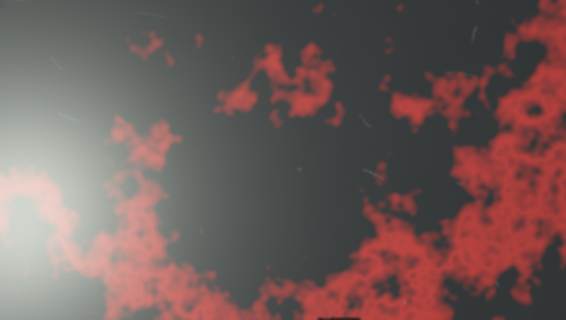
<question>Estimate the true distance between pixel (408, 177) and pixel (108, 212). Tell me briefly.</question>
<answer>The distance is about 5.8 inches.</answer>
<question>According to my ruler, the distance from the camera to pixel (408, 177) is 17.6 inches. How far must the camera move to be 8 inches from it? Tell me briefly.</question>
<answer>It works out to 9.6 inches.</answer>
